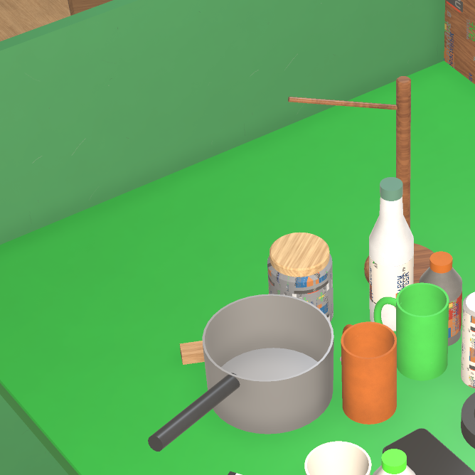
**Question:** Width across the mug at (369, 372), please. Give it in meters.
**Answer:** 0.07 metres

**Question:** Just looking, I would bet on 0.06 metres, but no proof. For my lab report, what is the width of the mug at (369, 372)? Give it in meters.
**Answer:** 0.07 metres

